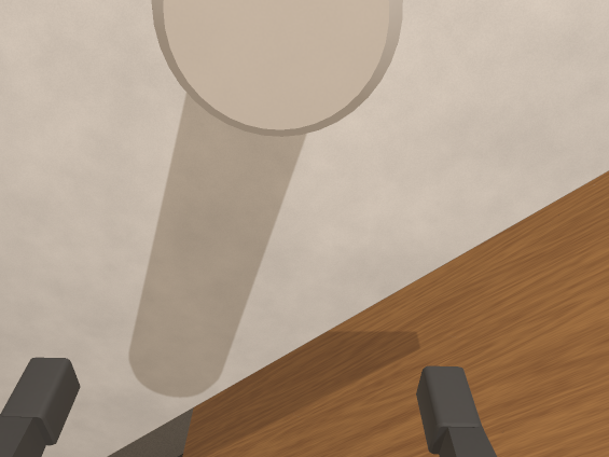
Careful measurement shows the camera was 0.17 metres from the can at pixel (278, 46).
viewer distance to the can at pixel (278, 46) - 0.17 metres.
